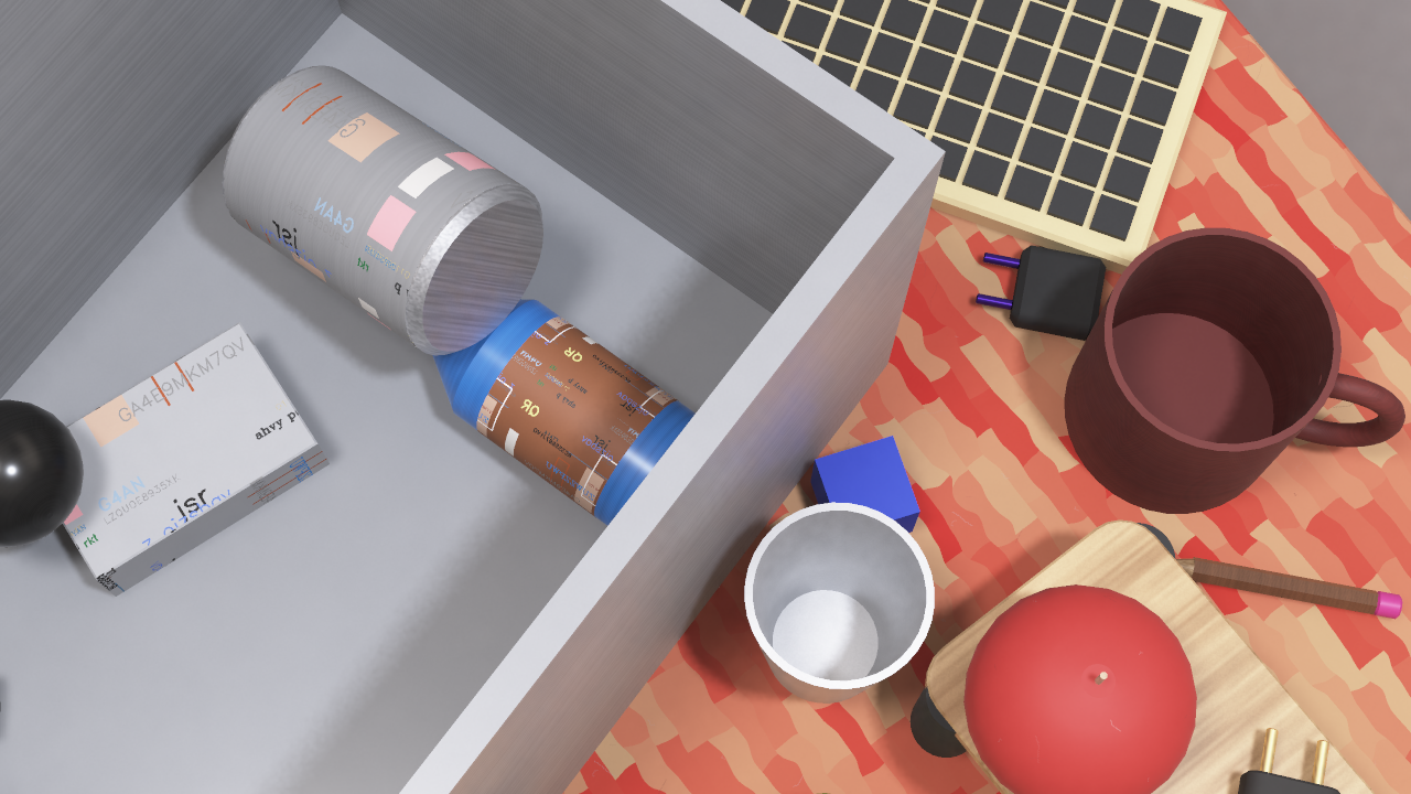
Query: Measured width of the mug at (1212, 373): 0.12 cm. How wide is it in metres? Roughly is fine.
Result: Roughly 0.12 metres. The 0.12 cm figure must have the wrong number or unit.
